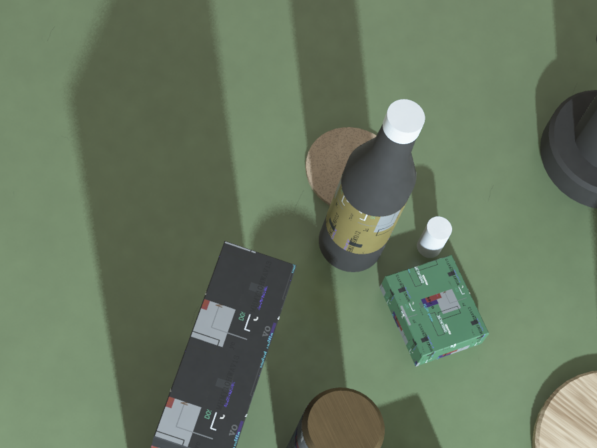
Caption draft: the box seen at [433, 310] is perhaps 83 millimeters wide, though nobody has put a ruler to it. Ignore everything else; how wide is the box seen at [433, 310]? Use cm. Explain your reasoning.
Distance: about 127.0 cm
Edges: (397, 326), (469, 293)
Span in the image = sqrt((469 - 397)^2 + (326 - 293)^2) = 79 px
Focal length: about 1420 px
Real span = distance * span in the image / focal length = 127.0 * 79 / 1420 = 7.1 cm
